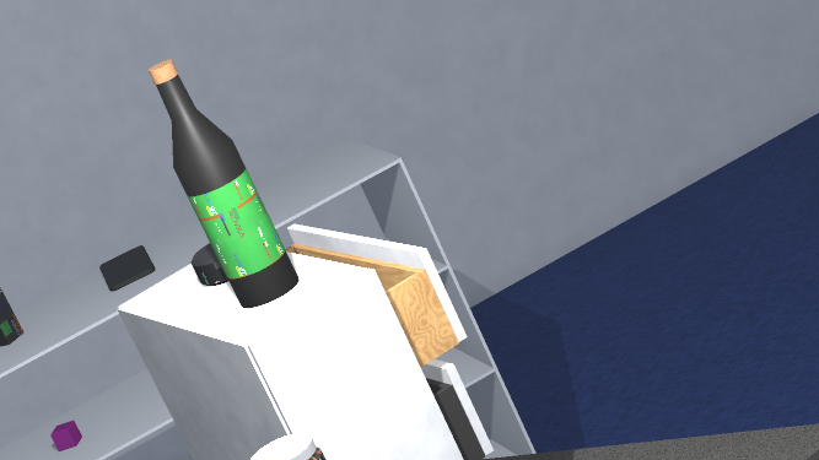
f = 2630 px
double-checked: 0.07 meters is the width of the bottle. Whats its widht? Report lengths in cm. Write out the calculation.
Real size = 7.0 cm (given)
Answer: 7.0 cm
